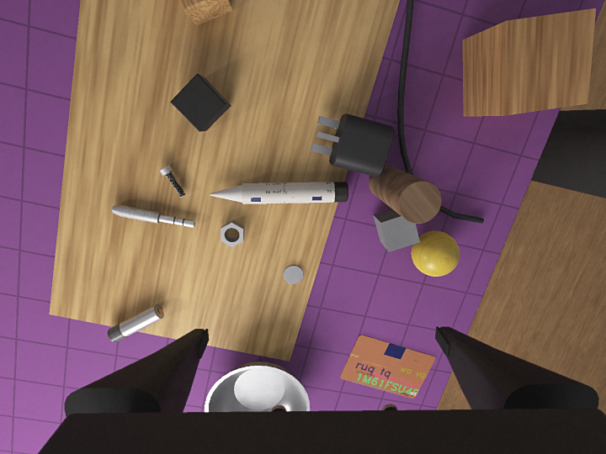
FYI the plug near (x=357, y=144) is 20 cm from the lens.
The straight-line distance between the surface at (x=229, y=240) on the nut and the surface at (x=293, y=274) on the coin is 4.8 cm.
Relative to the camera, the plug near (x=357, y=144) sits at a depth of 20 cm.
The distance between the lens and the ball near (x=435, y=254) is 21.9 cm.
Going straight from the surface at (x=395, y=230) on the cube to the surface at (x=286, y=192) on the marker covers 7 cm.
